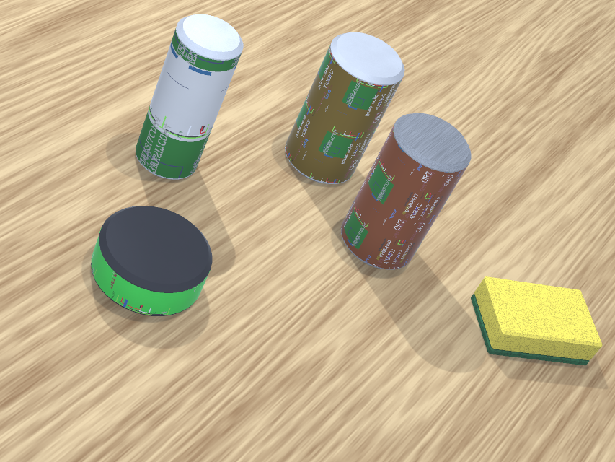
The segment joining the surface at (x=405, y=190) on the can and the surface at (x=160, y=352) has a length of 23 cm.
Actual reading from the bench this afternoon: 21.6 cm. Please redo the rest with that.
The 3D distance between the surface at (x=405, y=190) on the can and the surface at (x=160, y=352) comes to 21.6 cm.
